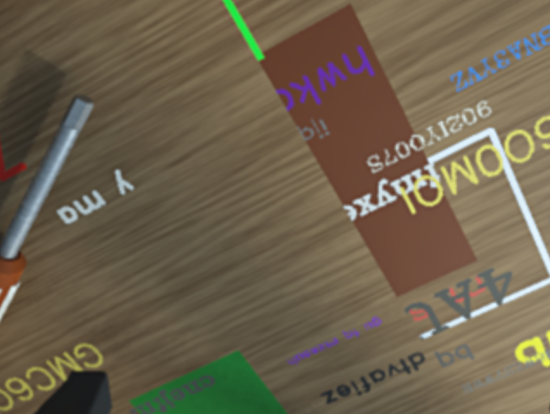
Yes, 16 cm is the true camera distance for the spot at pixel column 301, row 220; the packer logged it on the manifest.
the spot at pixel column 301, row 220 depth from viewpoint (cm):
16
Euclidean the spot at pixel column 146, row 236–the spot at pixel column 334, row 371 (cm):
7.3
